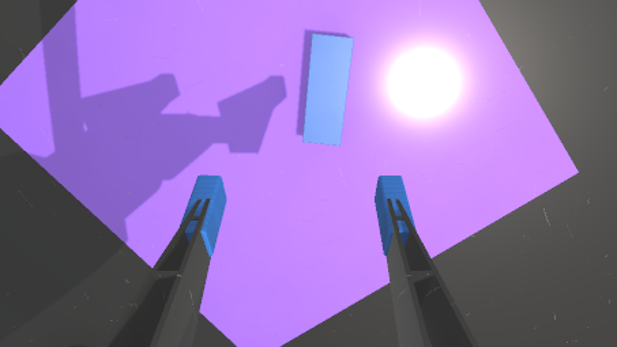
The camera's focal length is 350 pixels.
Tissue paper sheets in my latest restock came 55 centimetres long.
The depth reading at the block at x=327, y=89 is 29.3 centimetres.
